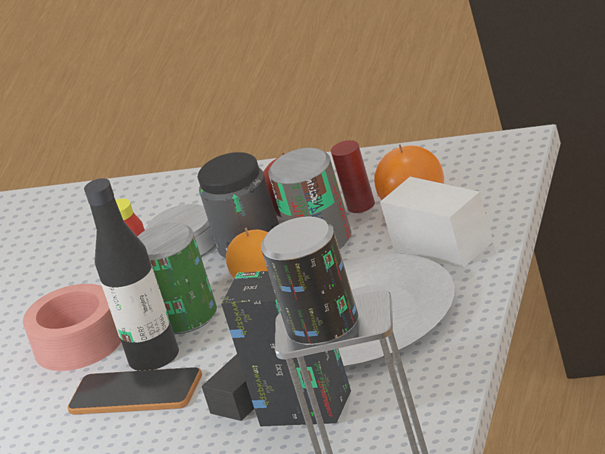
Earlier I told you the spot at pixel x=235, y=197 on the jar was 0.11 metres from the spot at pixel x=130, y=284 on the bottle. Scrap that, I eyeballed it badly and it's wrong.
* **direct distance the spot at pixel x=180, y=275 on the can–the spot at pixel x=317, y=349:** 0.51 metres
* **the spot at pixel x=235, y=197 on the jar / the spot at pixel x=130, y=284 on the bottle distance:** 0.22 metres
